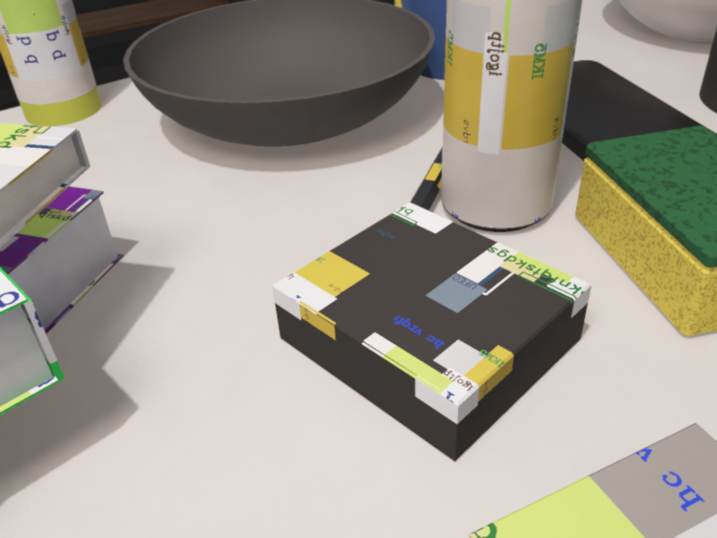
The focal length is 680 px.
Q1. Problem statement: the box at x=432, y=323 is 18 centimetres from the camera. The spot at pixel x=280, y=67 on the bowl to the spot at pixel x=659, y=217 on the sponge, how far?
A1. 23.4 centimetres

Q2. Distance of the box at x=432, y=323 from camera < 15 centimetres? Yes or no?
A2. No

